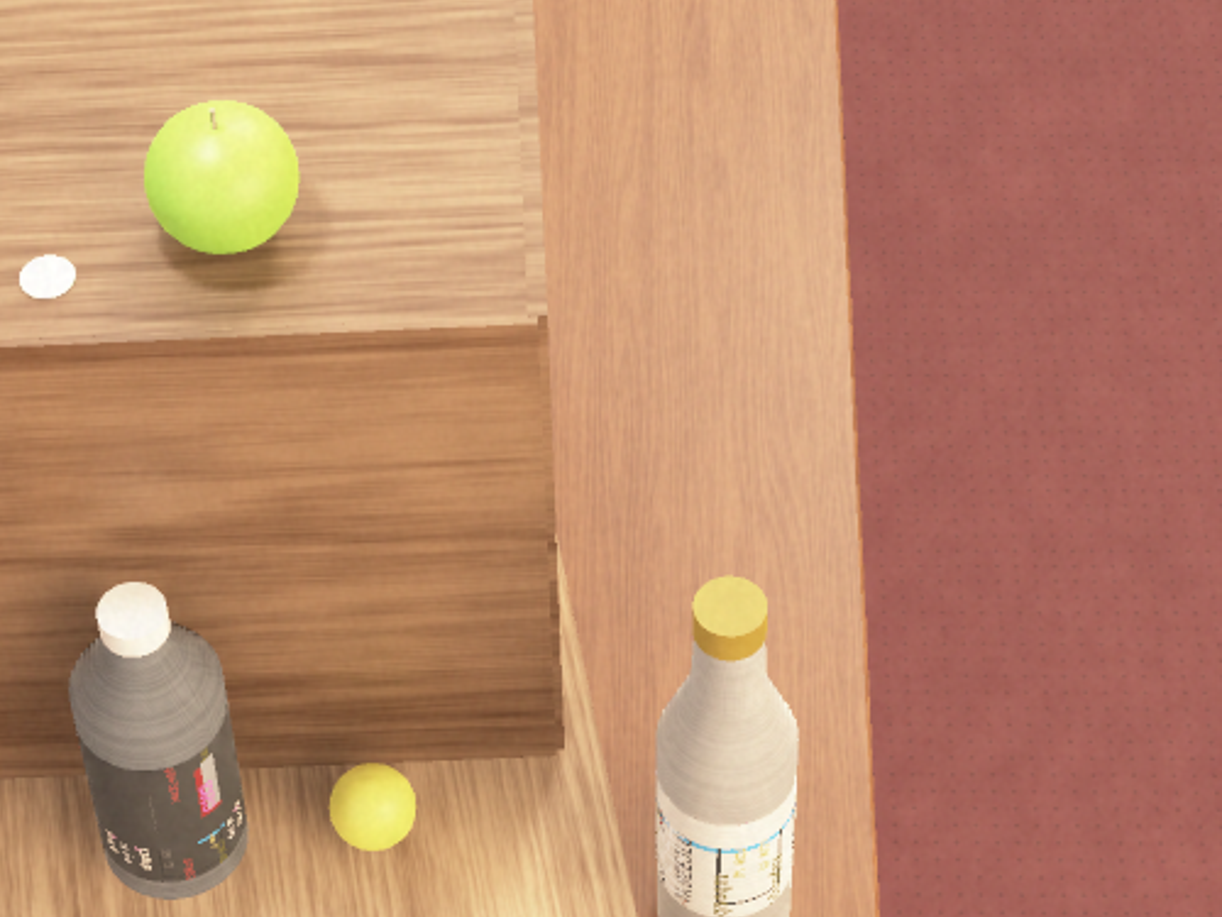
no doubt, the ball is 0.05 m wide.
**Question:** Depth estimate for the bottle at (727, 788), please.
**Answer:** 1.98 m

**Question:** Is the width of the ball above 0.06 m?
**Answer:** Nope

